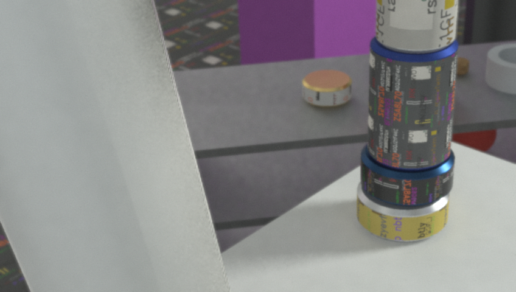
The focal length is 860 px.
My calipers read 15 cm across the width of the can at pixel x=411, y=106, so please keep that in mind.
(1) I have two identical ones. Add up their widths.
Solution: It works out to 30 cm.
